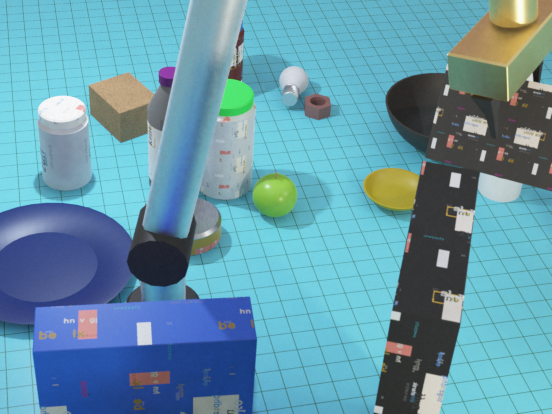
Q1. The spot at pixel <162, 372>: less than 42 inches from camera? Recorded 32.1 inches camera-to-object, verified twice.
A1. Yes.

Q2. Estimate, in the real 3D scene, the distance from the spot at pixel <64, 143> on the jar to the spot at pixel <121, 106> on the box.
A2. It comes to 5 inches.

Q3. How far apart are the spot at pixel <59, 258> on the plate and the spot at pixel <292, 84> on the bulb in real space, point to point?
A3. Straight line: 15.7 inches.

